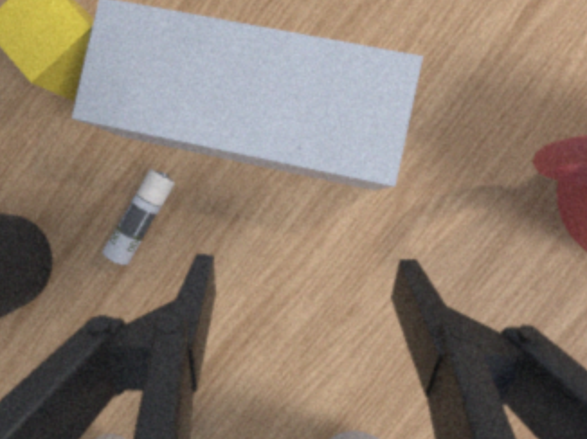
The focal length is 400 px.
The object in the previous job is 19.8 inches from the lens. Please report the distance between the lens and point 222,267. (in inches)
About 8.3 inches from the camera.
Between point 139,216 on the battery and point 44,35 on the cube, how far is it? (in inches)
Roughly 3.7 inches.
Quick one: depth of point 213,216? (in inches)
About 8.3 inches.
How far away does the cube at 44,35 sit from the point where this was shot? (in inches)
Close to 6.8 inches.
